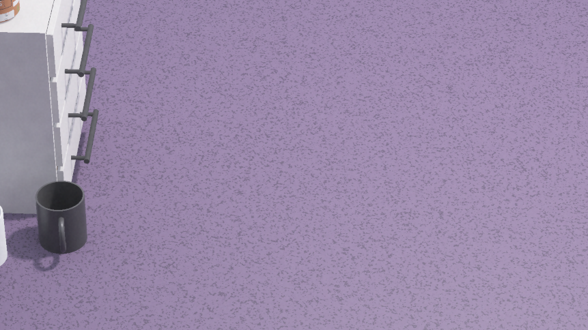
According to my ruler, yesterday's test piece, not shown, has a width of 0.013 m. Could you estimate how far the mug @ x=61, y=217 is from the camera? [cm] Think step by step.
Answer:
True span ~ 8.6 cm
Edge pixels: (36, 218), (85, 215)
Apparent span = sqrt((85 - 36)**2 + (218 - 215)**2) = 49 px
Focal length ~ 1680 px
Distance from the camera = focal length * true span / apparent span = 1680 * 8.6 / 49 = 294.9 cm
